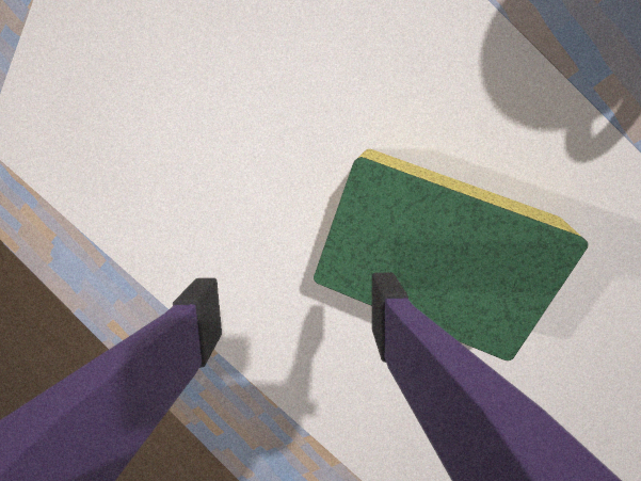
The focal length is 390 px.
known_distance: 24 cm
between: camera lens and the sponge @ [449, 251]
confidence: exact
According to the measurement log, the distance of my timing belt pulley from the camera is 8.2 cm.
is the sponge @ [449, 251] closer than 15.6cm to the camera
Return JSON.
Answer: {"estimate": false}
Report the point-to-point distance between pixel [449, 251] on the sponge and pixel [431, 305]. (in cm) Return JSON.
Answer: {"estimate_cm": 4}
